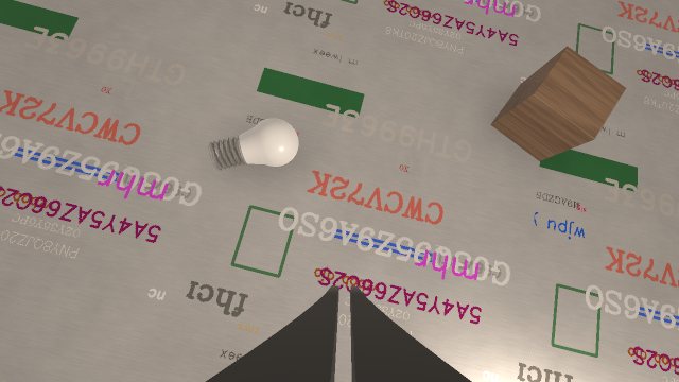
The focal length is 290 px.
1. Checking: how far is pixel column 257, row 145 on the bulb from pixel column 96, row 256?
~17 cm
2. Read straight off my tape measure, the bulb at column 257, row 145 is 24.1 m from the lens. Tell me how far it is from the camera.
About 24.1 cm, going by the photo. Is 24.1 m a typo?
